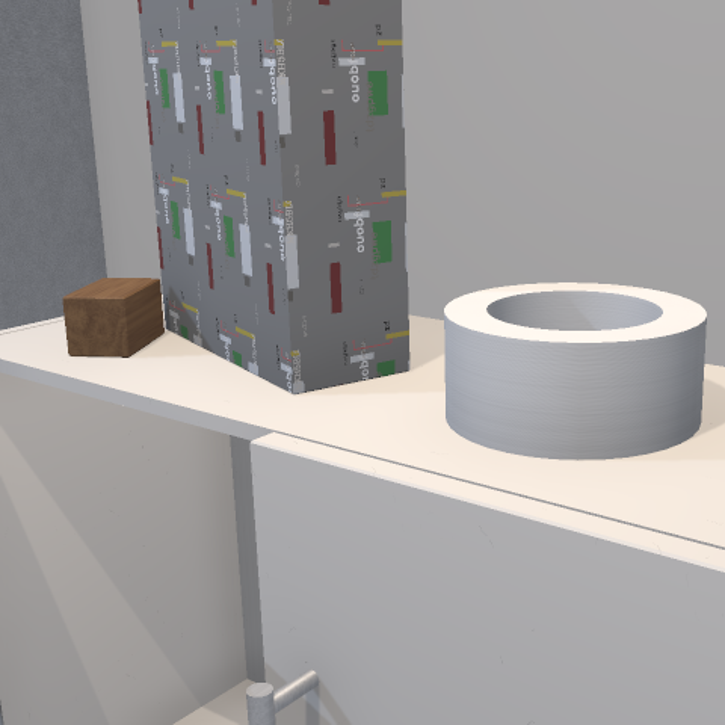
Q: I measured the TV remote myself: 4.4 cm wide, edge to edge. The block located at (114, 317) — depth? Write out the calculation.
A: Real size ~ 5.5 cm
Edge pixels: (65, 317), (162, 317)
Apparent size = 162 - 65 = 97 px
Focal length ~ 1100 px
Distance from the camera = focal length * real size / apparent size = 1100 * 5.5 / 97 = 62.4 cm
